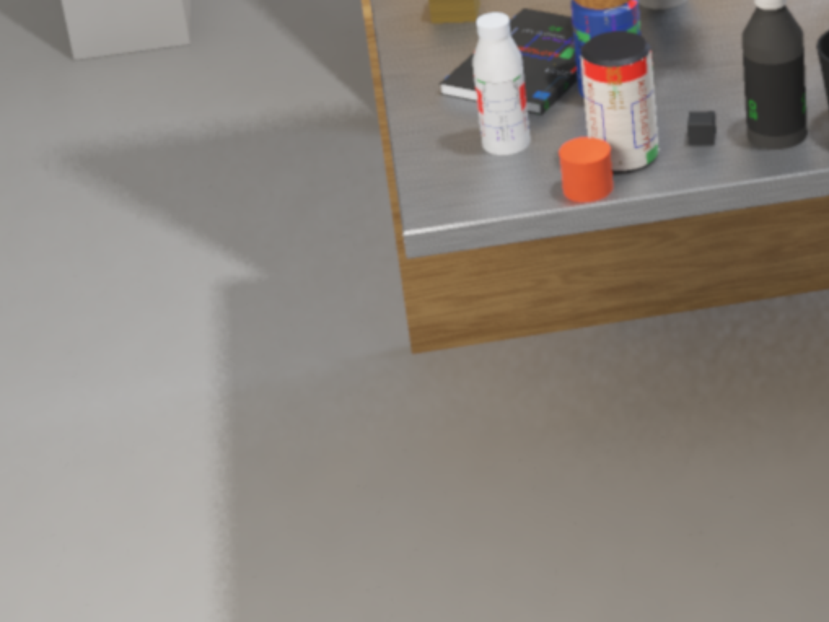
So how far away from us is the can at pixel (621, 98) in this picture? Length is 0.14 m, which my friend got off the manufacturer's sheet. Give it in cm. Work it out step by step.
True size ≈ 14.0 cm (given)
Opposite edges: (614, 31), (625, 172)
Size in the image = √((625 - 614)² + (172 - 31)²) = 141 px
Focal length ≈ 2330 px
Distance from the camera = focal length · true size / size in the image = 2330 · 14.0 / 141 = 231.3 cm
